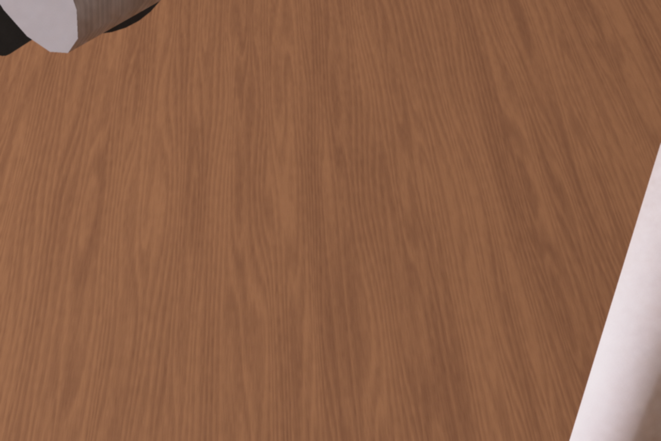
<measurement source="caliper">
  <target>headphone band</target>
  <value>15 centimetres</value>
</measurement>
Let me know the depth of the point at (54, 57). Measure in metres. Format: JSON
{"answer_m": 0.955}
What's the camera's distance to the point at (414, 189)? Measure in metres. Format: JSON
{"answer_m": 0.835}
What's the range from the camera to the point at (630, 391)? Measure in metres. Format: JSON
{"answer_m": 0.409}
